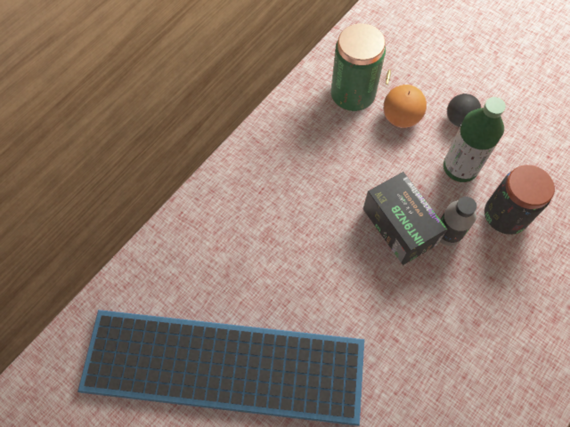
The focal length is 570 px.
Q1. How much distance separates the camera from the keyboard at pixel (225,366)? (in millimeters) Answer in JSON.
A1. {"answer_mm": 890}

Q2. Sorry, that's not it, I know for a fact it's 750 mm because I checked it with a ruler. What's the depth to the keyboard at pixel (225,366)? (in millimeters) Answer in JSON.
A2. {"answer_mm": 750}

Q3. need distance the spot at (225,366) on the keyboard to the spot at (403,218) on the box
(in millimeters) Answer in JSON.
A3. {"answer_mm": 310}

